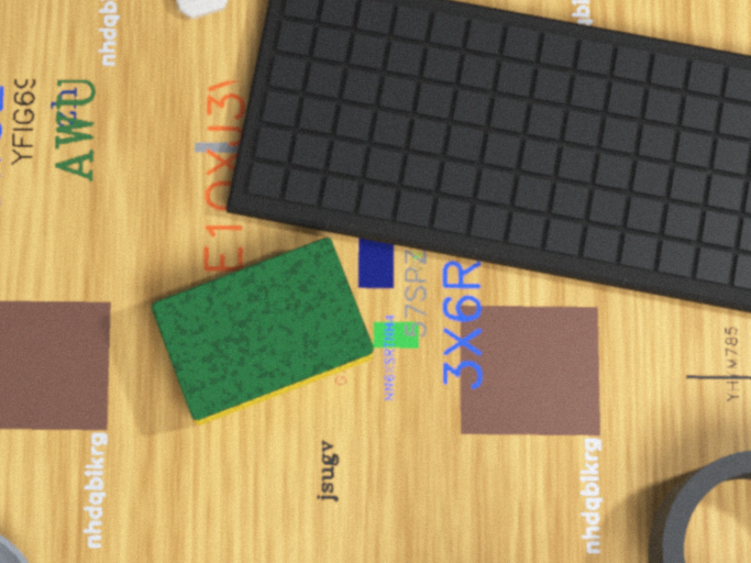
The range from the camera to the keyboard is 1173 mm.
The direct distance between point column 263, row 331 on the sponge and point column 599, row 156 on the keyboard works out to 193 mm.
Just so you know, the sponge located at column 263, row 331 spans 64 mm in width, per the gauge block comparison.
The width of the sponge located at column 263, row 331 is 64 mm.
